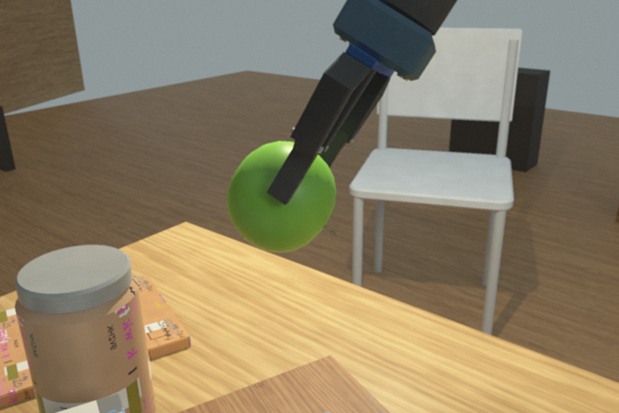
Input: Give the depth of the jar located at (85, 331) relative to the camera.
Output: 371 mm
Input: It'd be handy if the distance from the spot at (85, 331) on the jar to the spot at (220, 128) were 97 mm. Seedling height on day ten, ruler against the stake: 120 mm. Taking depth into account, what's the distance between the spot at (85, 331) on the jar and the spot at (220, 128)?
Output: 3813 mm
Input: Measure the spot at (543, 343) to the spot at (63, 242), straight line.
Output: 1840 mm
